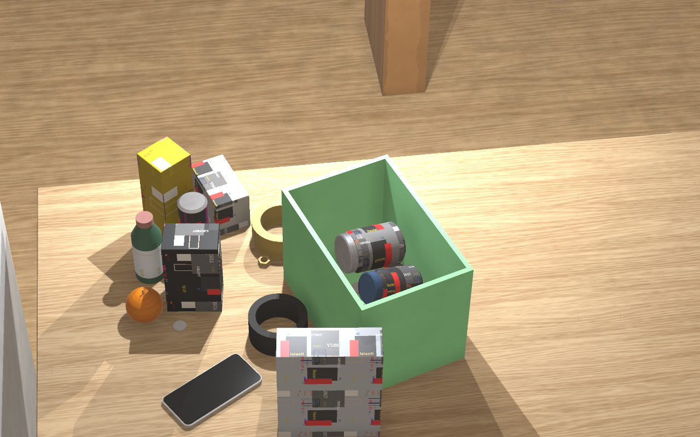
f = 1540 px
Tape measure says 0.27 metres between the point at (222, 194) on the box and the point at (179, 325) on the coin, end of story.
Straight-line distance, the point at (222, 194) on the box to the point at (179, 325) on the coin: 0.27 metres.
